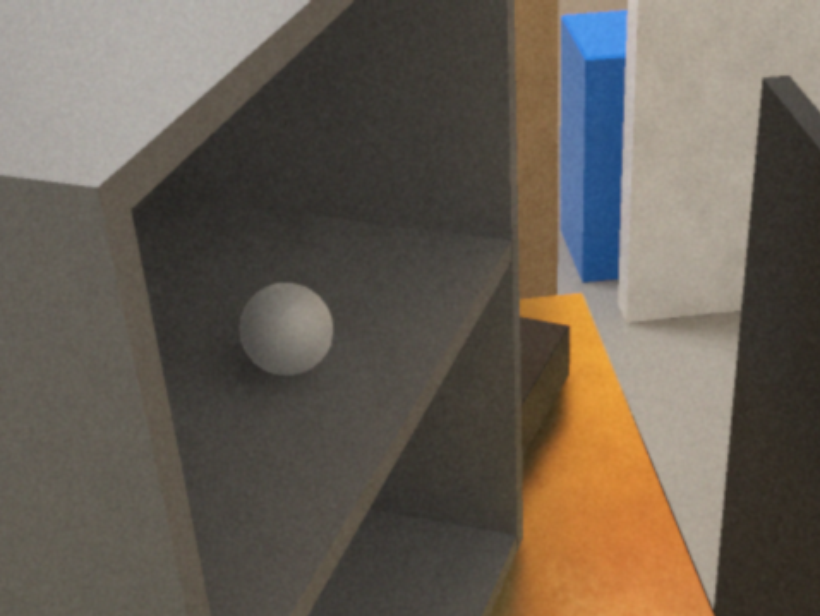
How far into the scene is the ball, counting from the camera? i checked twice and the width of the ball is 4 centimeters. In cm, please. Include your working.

Physical size ≈ 4.0 cm (your figure)
Edges: (241, 329), (331, 329)
Size in pixels = 331 - 241 = 90 px
Focal length ≈ 1410 px
Distance = focal length × physical size / size in pixels = 1410 × 4.0 / 90 = 62.7 cm
